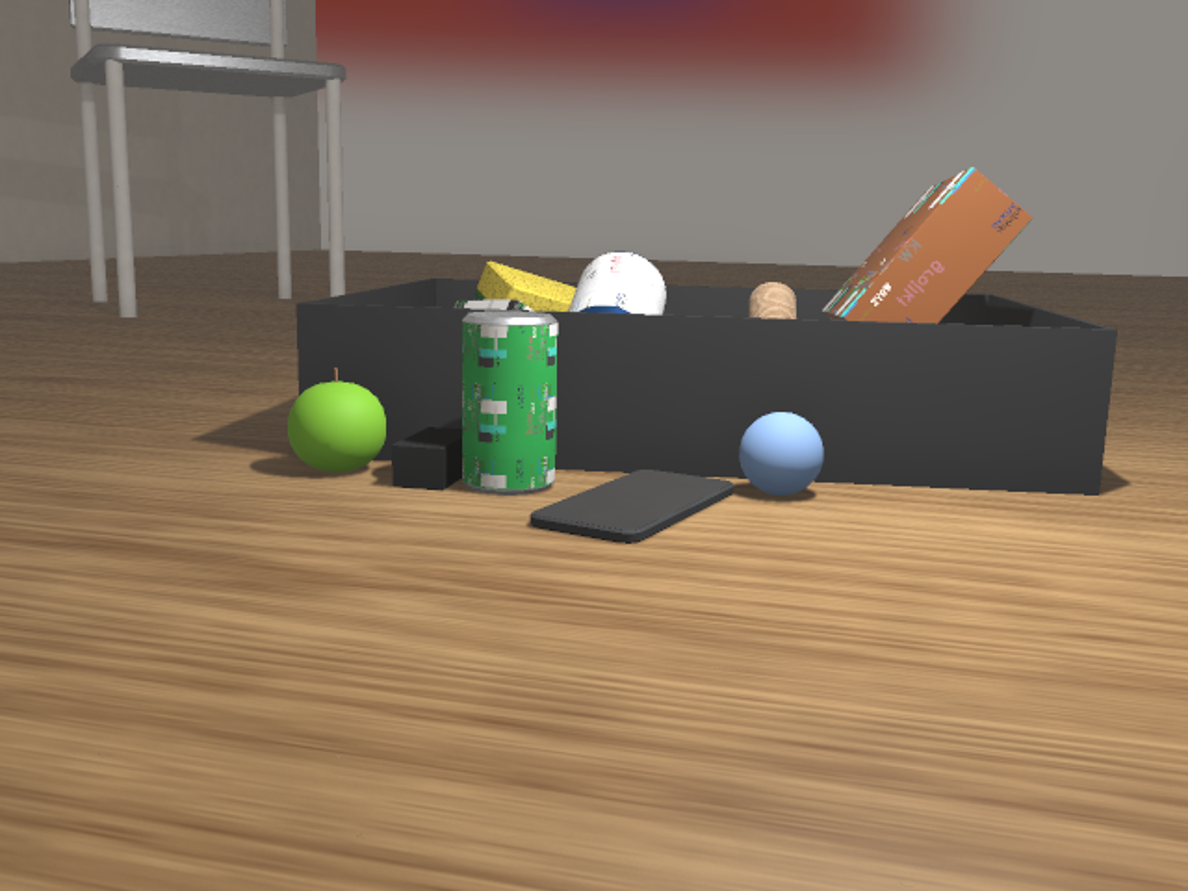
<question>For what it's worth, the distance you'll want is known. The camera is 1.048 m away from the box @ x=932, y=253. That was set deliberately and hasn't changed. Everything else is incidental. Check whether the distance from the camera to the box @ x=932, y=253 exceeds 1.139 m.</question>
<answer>No.</answer>
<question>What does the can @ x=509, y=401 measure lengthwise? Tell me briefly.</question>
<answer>It's 0.139 m long.</answer>
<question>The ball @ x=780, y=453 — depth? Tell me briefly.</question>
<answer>That's 0.858 m.</answer>
